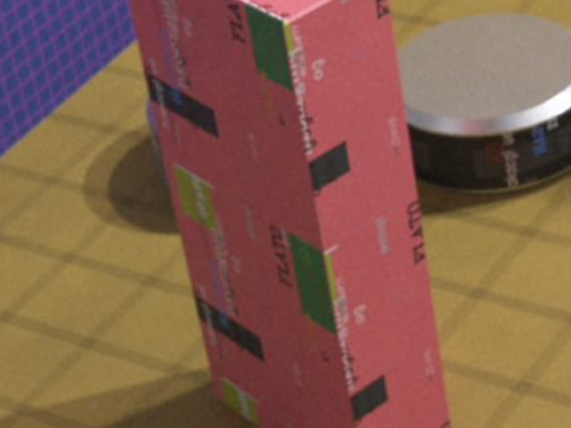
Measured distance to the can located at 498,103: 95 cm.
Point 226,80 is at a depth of 75 cm.
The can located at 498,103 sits 95 cm from the camera.
